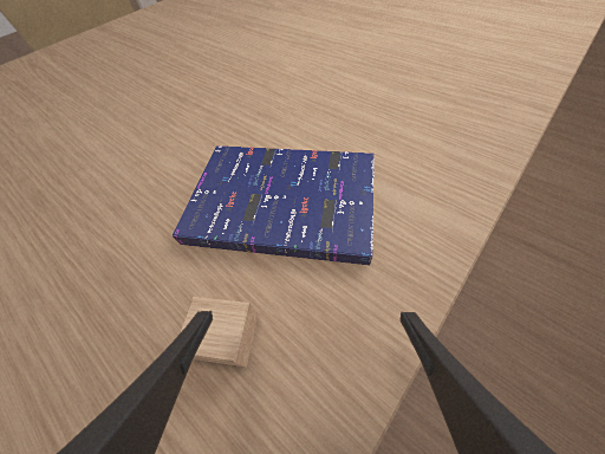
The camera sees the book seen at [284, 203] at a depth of 0.246m.
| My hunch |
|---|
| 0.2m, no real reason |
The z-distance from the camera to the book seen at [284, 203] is 0.246m.
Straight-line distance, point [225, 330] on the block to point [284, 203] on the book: 0.122m.
